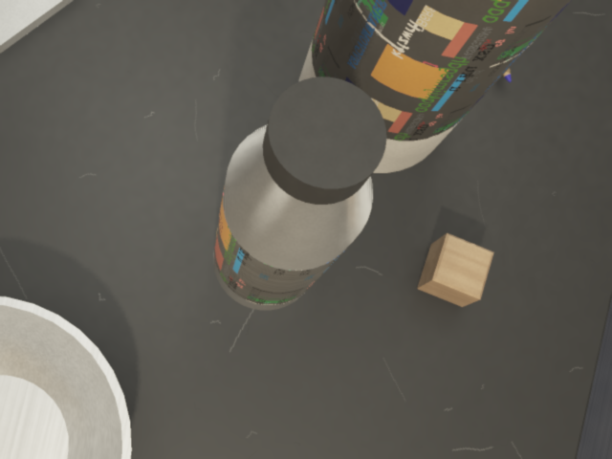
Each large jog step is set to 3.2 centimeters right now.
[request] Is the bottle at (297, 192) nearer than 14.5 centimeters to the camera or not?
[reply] No
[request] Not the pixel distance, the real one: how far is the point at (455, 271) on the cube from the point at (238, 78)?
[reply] Approximately 13.6 centimeters
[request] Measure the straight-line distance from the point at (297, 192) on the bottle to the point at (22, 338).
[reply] Approximately 15 centimeters
